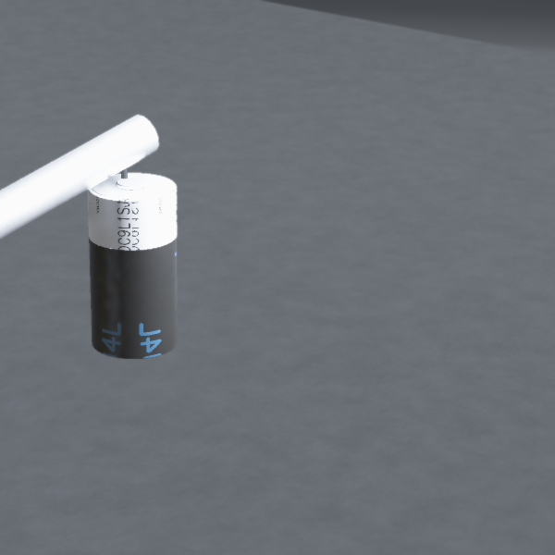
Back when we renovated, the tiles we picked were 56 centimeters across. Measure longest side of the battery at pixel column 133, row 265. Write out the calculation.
Distance from the camera ~ 53.6 cm
Endpoints: (131, 174), (133, 358)
Apparent span = sqrt((133 - 131)**2 + (358 - 174)**2) = 184 px
Focal length ~ 1810 px
Real span = distance from the camera * apparent span / focal length = 53.6 * 184 / 1810 = 5.4 cm
